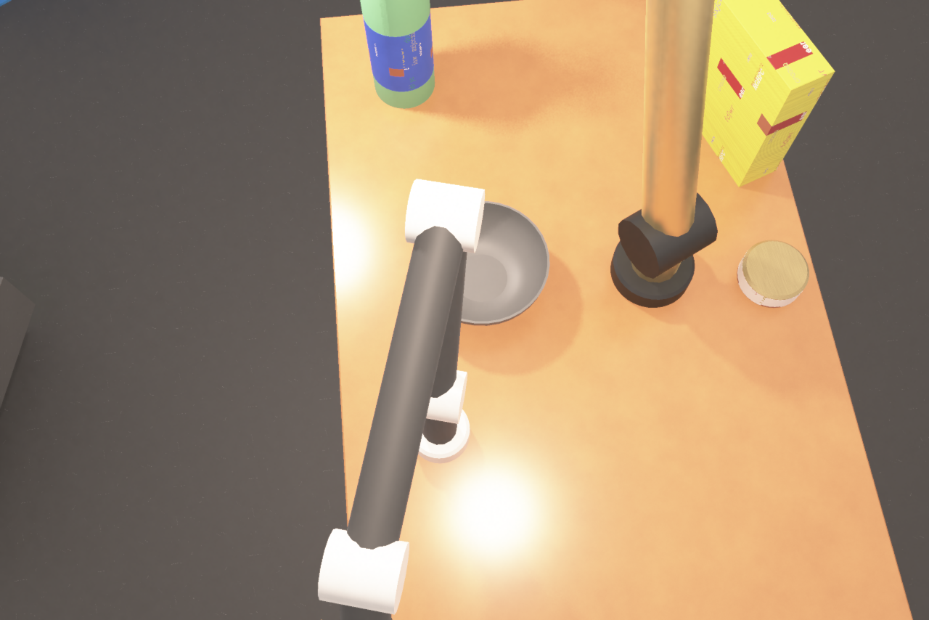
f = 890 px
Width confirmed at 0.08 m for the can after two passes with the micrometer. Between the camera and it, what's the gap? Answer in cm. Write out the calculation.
Actual size ≈ 8.0 cm (from the question)
Edge pixels: (746, 252), (798, 294)
Apparent size = √((798 - 746)² + (294 - 252)²) = 67 px
Depth = focal length × actual size / apparent size = 890 × 8.0 / 67 = 106.3 cm
